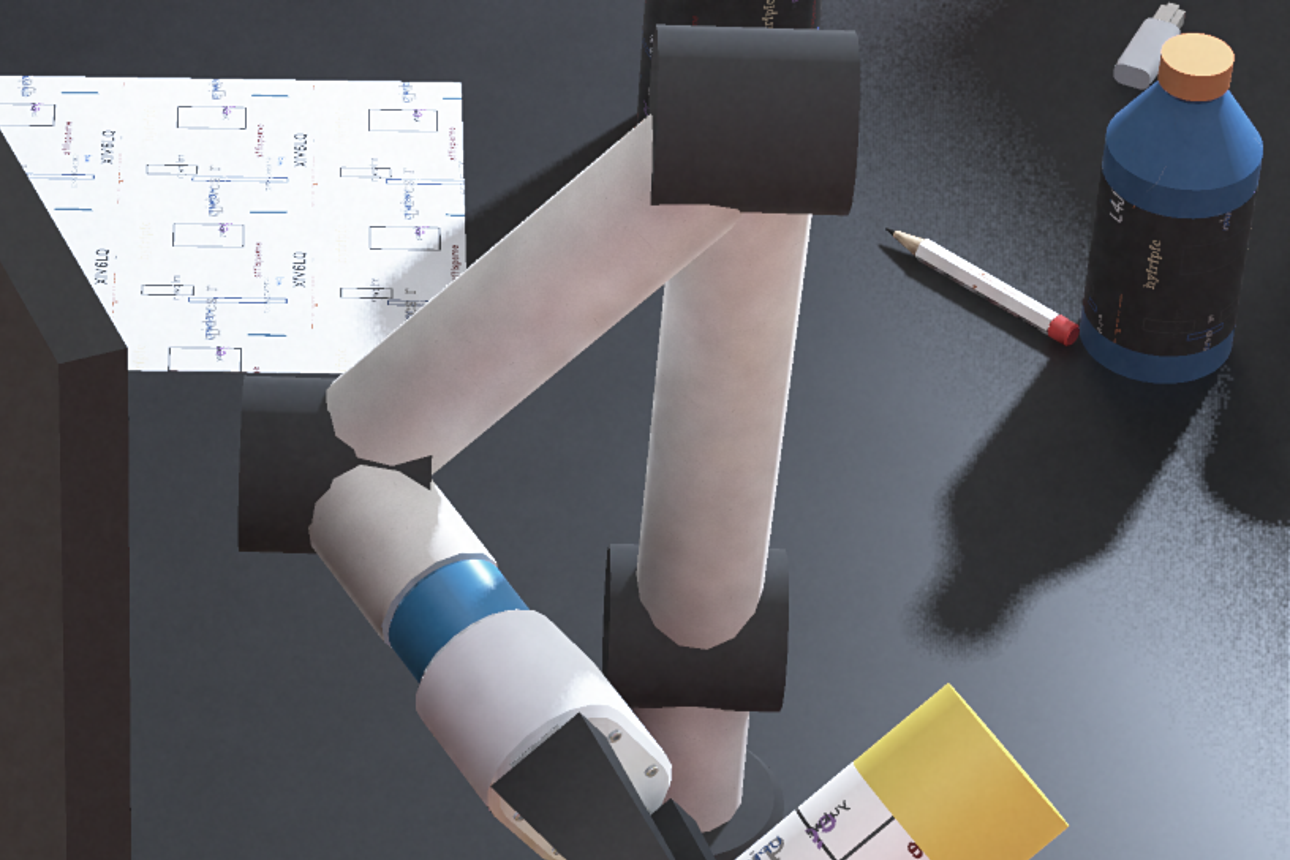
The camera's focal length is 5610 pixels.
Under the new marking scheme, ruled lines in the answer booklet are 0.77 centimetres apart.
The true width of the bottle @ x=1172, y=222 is 6 centimetres.
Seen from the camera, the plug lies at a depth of 256 centimetres.
